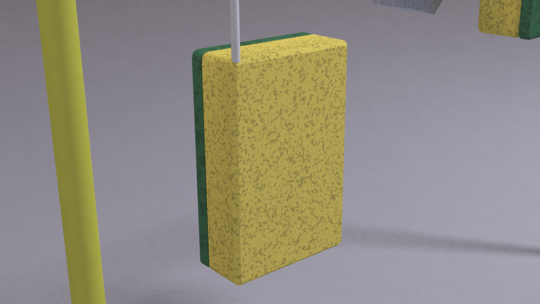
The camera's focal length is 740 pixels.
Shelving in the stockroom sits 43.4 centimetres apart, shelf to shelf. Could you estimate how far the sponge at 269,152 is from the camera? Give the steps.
Physical size ~ 10.1 cm
Edge pixels: (268, 37), (278, 269)
Size in the image = sqrt((278 - 268)**2 + (269 - 37)**2) = 232 px
Distance from the camera = focal length * physical size / size in the image = 740 * 10.1 / 232 = 32.2 cm
